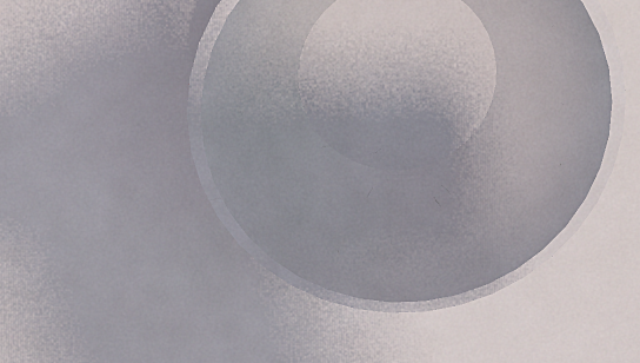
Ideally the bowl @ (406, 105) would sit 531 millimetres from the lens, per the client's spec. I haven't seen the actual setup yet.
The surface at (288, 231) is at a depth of 224 millimetres.
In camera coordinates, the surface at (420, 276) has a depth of 225 millimetres.
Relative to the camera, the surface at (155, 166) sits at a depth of 246 millimetres.
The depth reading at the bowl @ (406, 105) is 233 millimetres.
